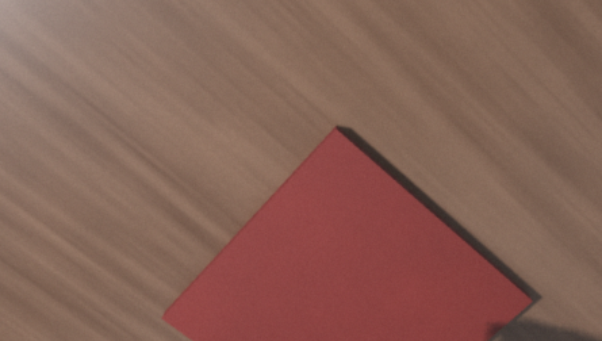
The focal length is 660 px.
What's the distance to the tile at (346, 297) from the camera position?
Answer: 22.5cm
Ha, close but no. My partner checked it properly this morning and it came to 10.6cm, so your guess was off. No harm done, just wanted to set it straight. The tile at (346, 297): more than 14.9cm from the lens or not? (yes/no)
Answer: No
